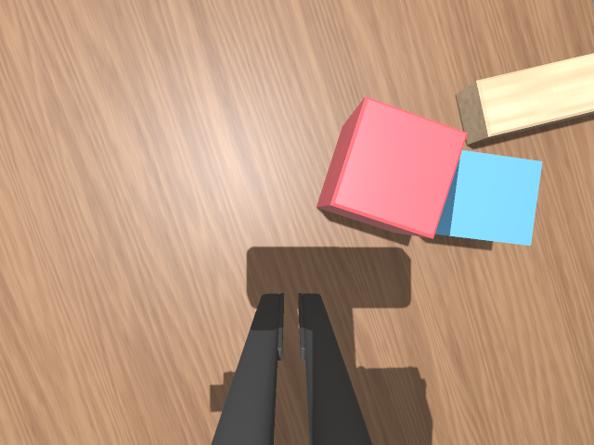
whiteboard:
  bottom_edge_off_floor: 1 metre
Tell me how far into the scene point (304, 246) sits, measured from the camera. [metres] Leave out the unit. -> 0.151
